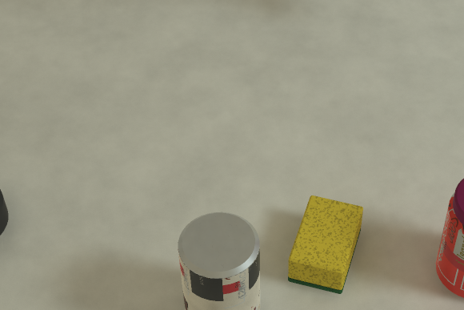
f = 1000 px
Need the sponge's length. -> approx. 9.2 centimetres
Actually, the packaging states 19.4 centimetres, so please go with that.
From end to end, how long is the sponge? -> 19.4 centimetres
